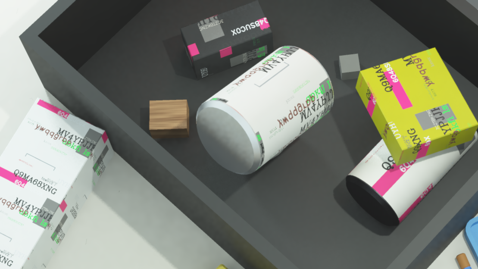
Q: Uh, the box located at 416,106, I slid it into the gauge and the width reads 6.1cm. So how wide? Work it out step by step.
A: Physical size ≈ 6.1 cm, as given
There's nothing to calculate: the width is 6.1 cm.
